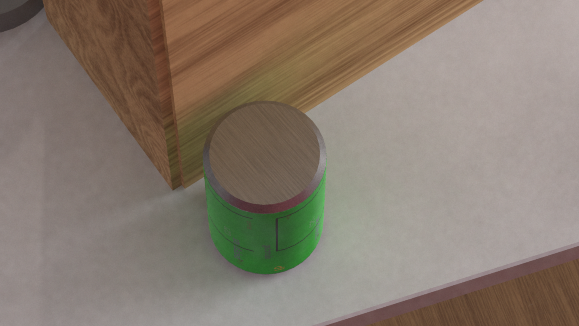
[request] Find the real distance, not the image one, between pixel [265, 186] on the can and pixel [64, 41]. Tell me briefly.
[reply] 23.2 cm or so.
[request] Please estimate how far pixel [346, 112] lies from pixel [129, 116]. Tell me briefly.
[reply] Straight line: 14.6 cm.
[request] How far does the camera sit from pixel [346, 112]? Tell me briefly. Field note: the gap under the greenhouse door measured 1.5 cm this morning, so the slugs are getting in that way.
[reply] 123.9 cm from the camera.
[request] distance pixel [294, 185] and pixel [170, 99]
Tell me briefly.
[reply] roughly 8.9 cm
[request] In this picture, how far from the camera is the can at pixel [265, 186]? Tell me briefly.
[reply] Roughly 109.7 cm from the viewpoint.
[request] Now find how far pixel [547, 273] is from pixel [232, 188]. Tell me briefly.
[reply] approx 98.5 cm
